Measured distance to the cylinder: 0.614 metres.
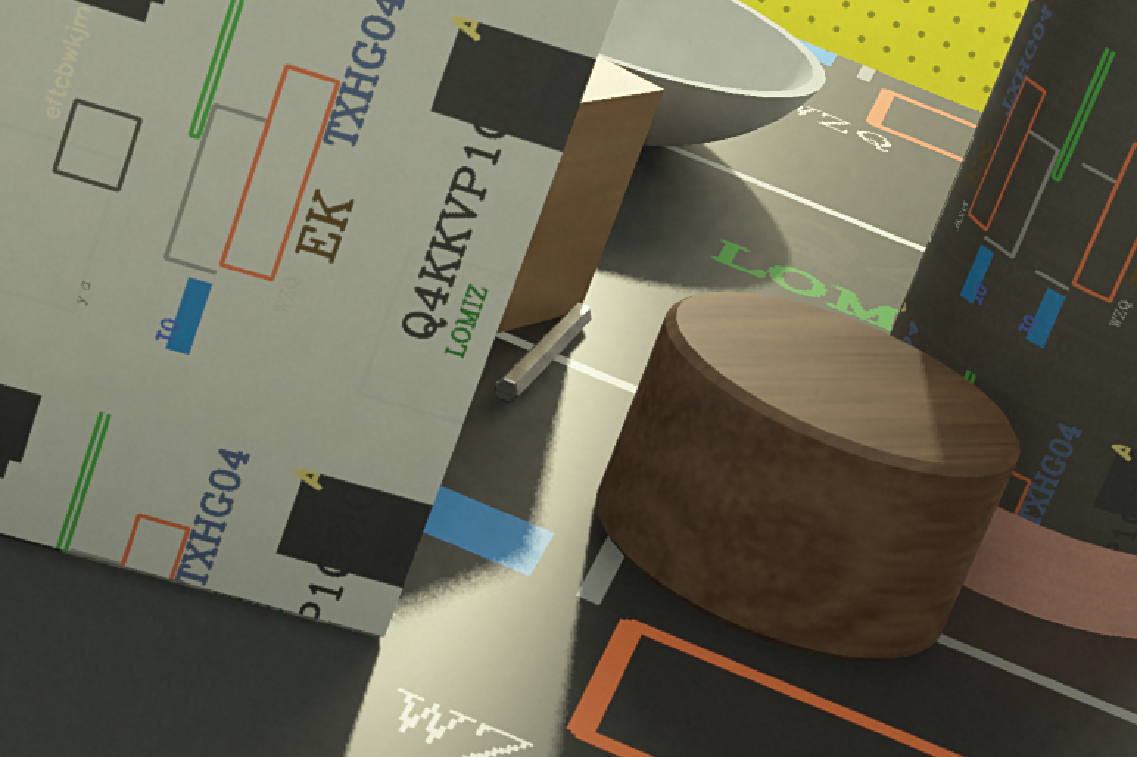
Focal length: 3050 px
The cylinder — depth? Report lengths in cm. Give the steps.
Depth ≈ 61.4 cm, as given
There's nothing to calculate: the depth is 61.4 cm.
